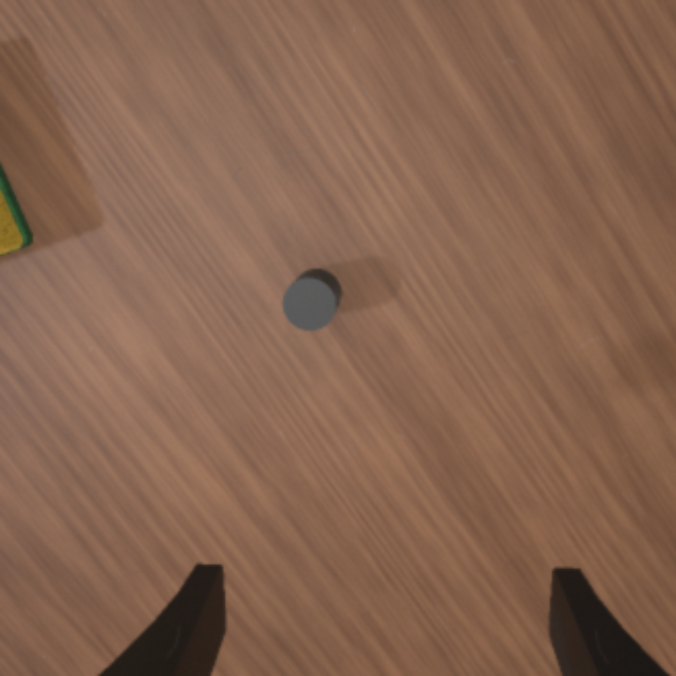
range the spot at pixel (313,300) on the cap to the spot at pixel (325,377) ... 3.8 centimeters
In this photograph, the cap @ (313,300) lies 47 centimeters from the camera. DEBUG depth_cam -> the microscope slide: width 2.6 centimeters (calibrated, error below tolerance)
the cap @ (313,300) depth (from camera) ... 47 centimeters
